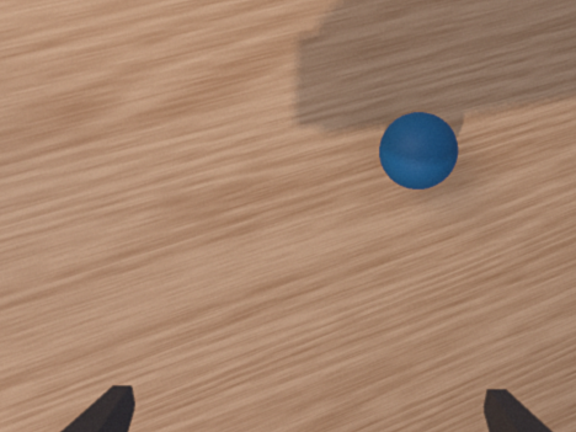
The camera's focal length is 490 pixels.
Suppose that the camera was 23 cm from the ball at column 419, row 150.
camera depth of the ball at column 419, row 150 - 23 cm
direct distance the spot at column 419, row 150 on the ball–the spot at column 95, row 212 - 15.8 cm
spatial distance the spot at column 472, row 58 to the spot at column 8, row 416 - 30.8 cm
